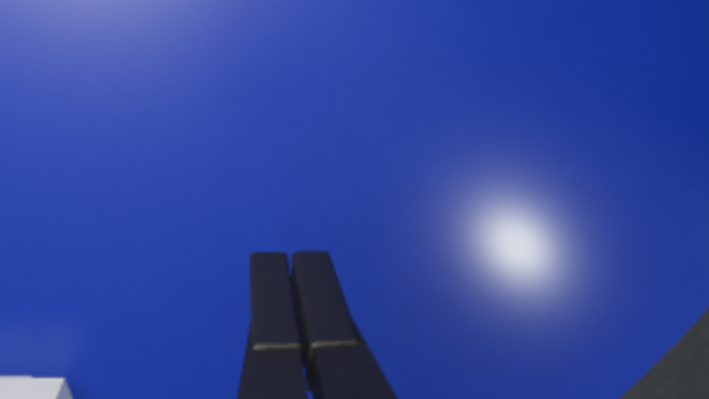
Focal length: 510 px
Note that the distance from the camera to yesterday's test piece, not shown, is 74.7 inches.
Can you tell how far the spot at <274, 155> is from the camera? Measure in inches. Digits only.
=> 8.9
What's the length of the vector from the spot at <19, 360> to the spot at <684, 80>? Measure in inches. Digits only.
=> 17
